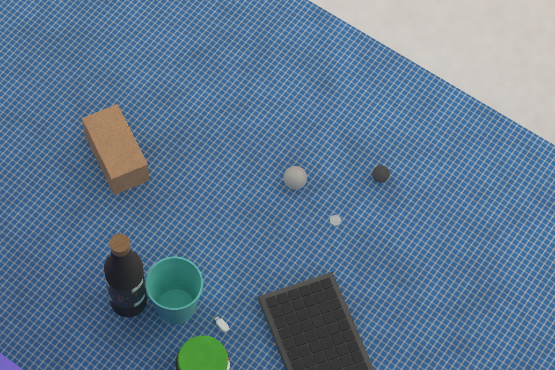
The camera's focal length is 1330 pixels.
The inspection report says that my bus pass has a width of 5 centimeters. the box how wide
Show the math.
Depth: about 221.7 cm
Edge pixels: (96, 158), (135, 139)
Span in the image = sqrt((135 - 96)^2 + (158 - 139)^2) = 43 px
Real span = depth * span in the image / focal length = 221.7 * 43 / 1330 = 7.2 cm
